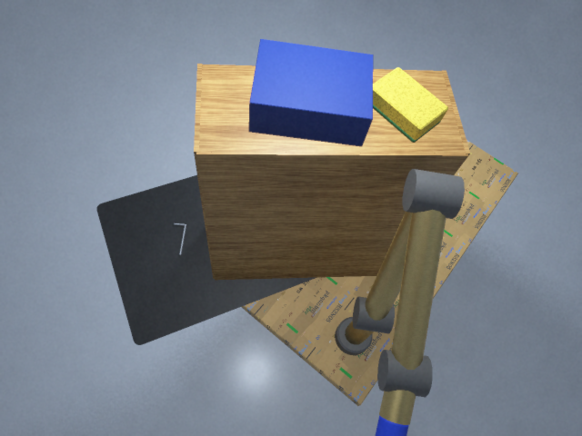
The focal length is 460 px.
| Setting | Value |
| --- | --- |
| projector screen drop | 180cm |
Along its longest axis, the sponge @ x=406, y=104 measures 10.7cm.
